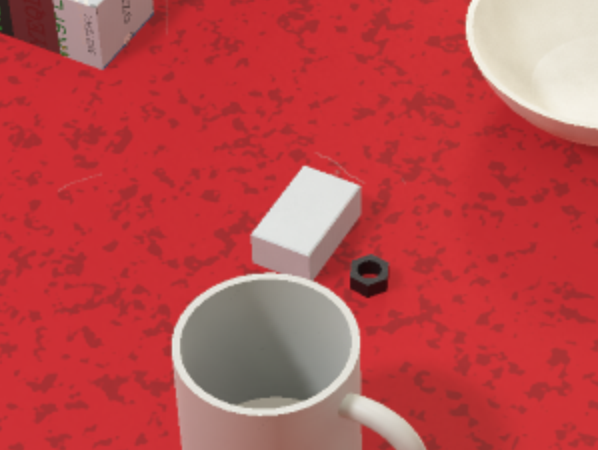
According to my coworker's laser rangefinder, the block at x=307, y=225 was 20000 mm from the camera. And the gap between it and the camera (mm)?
Roughly 971 mm. The 20000 mm figure must have the wrong number or unit.
